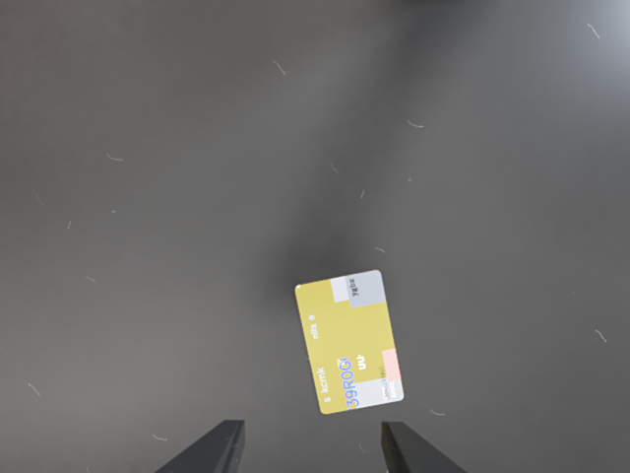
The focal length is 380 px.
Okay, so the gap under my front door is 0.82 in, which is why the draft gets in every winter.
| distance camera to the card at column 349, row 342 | 9 in |
